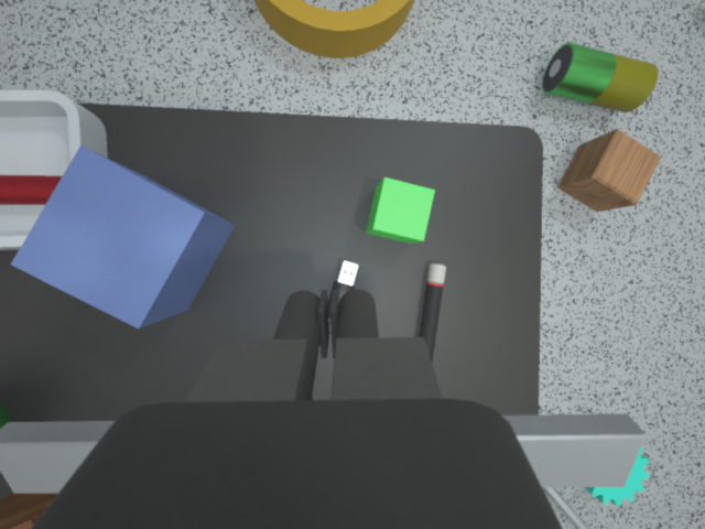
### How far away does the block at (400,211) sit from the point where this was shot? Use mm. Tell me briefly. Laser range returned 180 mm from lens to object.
From what you told me, 180 mm.

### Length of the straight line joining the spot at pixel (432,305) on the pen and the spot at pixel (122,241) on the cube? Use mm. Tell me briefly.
153 mm

